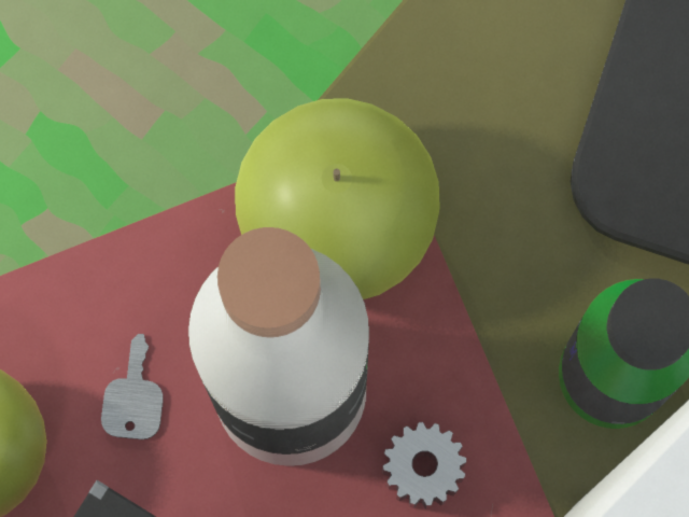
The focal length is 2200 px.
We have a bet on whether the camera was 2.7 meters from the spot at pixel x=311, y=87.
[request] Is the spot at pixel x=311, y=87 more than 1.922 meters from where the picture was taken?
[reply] no
